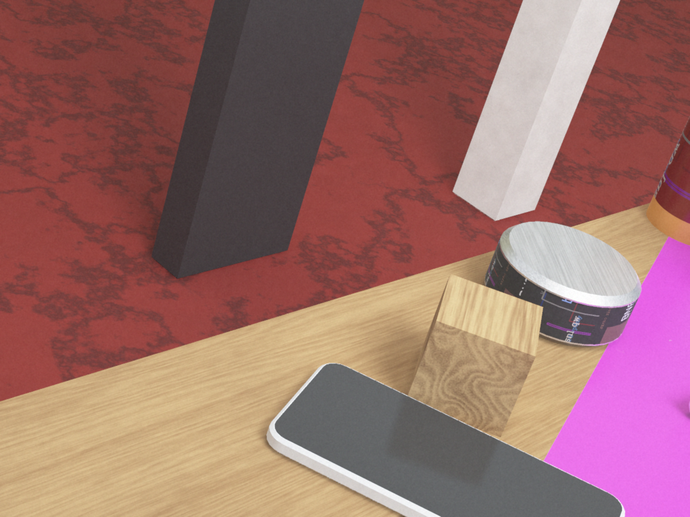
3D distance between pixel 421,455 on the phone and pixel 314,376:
66mm.
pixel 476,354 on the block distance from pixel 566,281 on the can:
120mm.
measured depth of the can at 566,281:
722mm.
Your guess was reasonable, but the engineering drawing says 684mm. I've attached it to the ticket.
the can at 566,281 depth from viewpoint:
684mm.
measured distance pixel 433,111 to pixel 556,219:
423mm.
